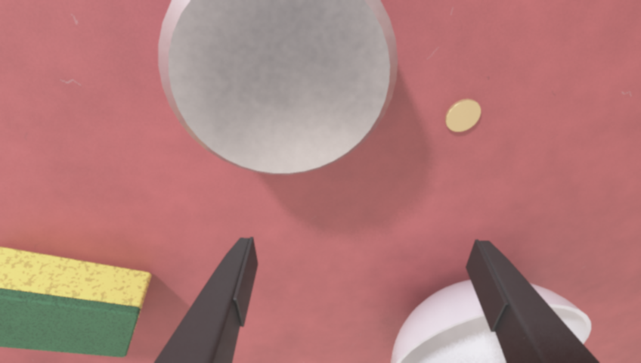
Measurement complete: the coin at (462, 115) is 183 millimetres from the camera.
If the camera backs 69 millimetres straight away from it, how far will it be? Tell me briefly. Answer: Going by the figure you gave, it's 252 millimetres.
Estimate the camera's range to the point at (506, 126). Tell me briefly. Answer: It's 194 millimetres away.
